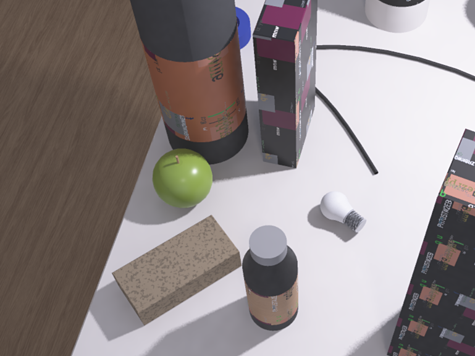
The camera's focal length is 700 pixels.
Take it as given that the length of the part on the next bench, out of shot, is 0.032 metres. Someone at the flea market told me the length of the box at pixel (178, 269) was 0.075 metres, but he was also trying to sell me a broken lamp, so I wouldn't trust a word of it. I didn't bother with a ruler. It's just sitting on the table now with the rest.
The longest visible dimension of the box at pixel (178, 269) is 0.11 metres.
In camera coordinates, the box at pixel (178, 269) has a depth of 0.656 metres.
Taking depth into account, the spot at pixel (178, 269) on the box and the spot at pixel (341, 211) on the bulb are 0.169 metres apart.
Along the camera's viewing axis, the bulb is 0.697 metres out.
